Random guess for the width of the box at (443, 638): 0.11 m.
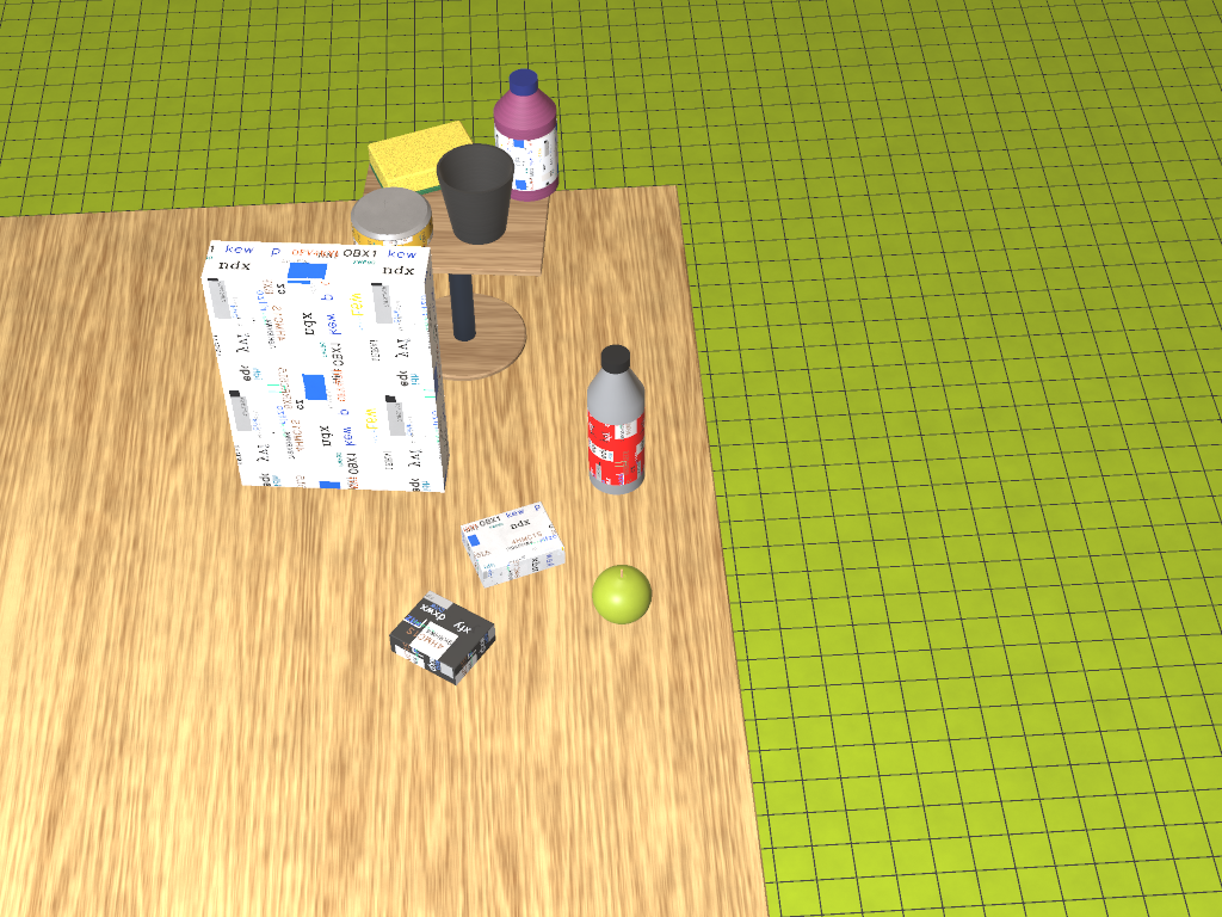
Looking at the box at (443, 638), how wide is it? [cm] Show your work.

Distance ≈ 218.0 cm
Edge pixels: (405, 617), (480, 657)
Span in the image = √((480 − 405)² + (657 − 617)²) = 85 px
Focal length ≈ 2190 px
Real span = distance × span in the image ÷ focal length = 218.0 × 85 ÷ 2190 = 8.5 cm
